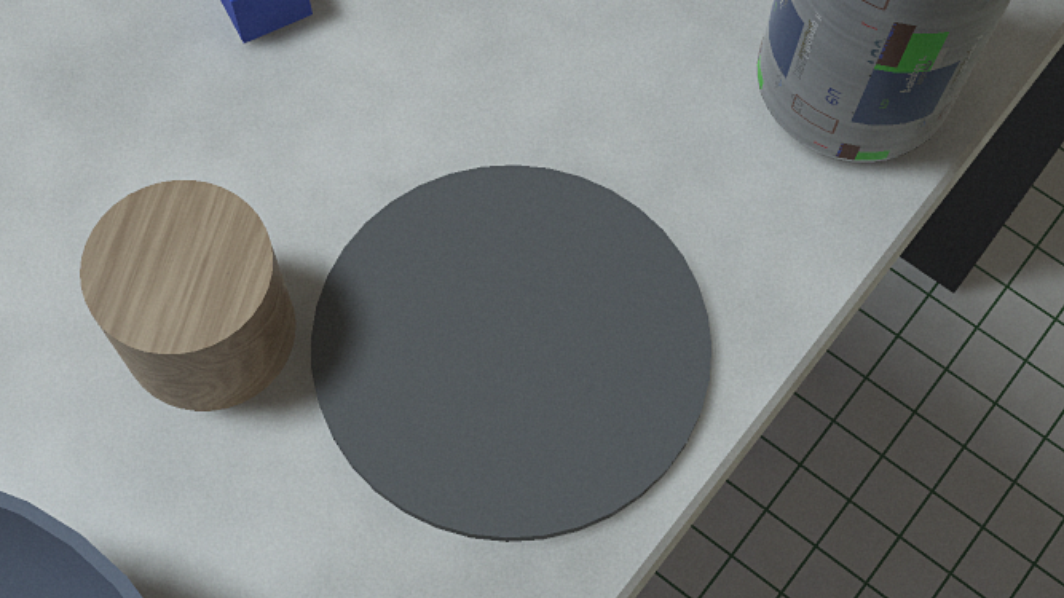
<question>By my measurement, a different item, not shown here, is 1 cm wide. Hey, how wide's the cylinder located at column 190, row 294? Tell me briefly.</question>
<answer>4 cm, roughly.</answer>
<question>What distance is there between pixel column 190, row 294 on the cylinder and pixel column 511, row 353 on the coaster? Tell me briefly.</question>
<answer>Straight line: 8 cm.</answer>
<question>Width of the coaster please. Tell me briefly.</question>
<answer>Just about 10 cm.</answer>
